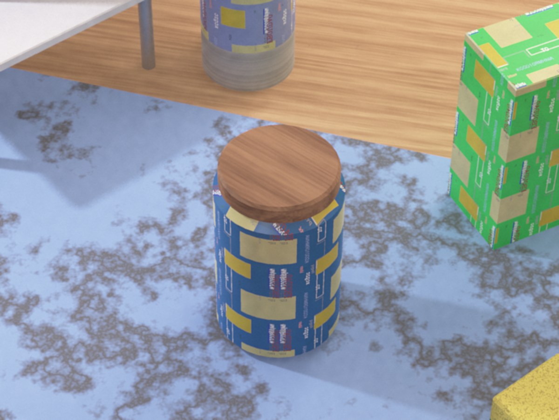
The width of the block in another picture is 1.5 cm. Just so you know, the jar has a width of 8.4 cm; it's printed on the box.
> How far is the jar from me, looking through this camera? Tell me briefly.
The scene depth at the jar is 105.3 cm.
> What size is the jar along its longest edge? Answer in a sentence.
The overall length of the jar works out to 16.2 cm.
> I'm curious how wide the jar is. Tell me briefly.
In reality, the jar is 8.4 cm wide.
